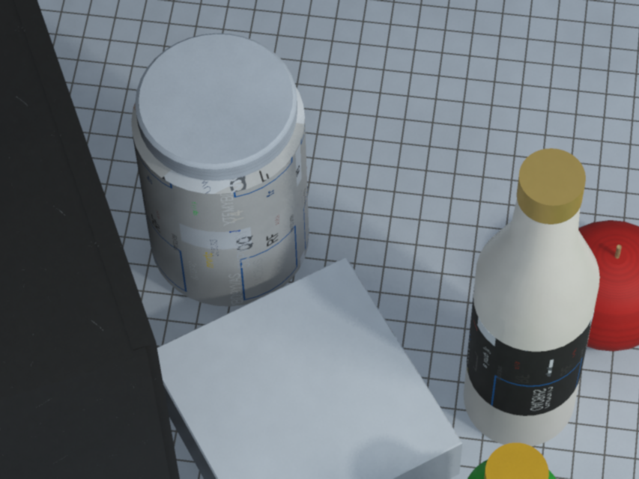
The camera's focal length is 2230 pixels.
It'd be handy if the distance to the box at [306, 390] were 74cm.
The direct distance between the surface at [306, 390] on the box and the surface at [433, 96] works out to 22cm.
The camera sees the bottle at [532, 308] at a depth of 106cm.
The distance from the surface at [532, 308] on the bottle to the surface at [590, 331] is 13cm.
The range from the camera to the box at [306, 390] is 116cm.
